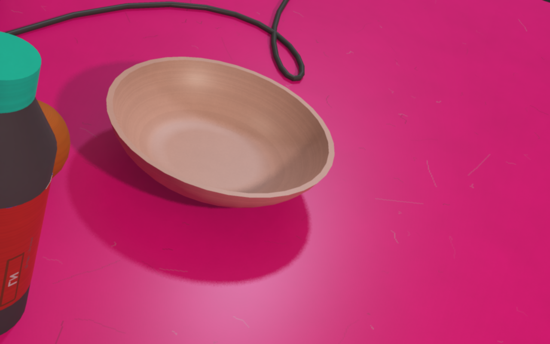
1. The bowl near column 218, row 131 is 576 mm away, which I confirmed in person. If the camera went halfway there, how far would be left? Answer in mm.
288 mm.
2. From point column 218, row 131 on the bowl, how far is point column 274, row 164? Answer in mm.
39 mm.
